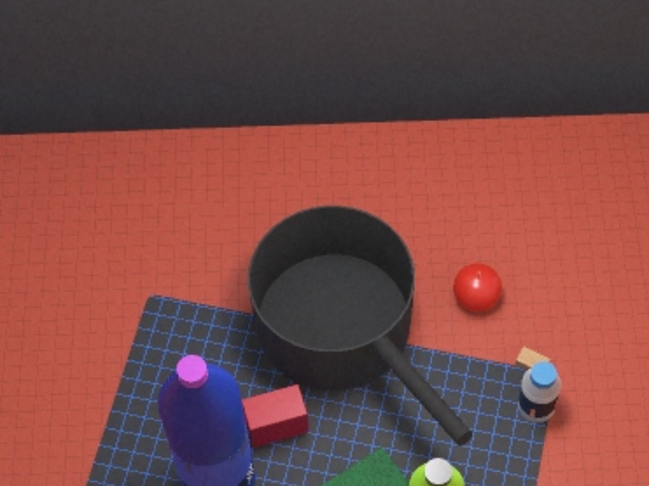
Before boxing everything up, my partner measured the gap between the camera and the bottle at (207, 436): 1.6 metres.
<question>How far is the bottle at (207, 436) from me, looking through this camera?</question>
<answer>1.6 metres</answer>
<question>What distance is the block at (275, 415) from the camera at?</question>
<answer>about 1.8 metres</answer>
